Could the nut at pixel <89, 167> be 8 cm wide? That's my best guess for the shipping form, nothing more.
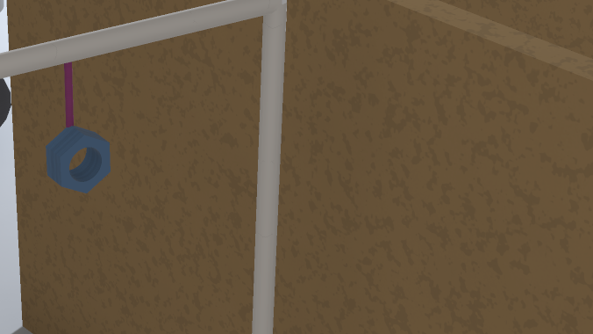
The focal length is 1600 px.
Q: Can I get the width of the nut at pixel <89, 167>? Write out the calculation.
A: Distance ≈ 44.9 cm
Edge pixels: (55, 181), (100, 136)
Size in the image = √((100 - 55)² + (181 - 136)²) = 64 px
True size = distance × size in the image / focal length = 44.9 × 64 / 1600 = 1.8 cm
